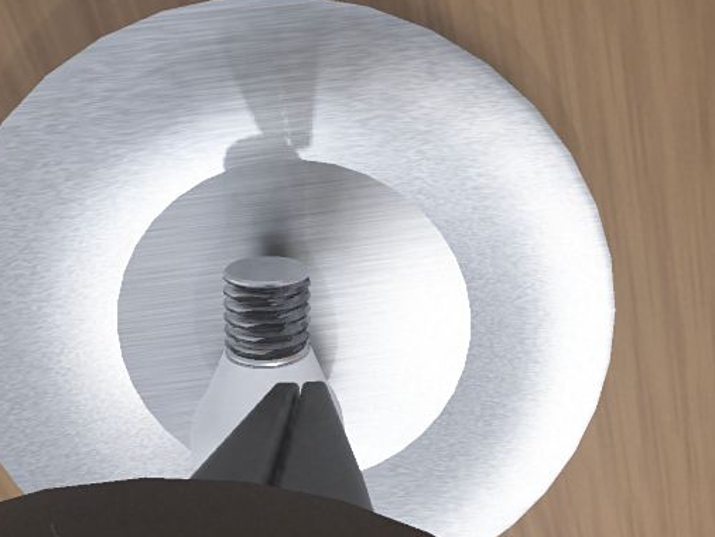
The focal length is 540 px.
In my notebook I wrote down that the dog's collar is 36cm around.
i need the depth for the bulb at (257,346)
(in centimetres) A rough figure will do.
16

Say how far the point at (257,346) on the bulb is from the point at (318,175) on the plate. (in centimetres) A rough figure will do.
6

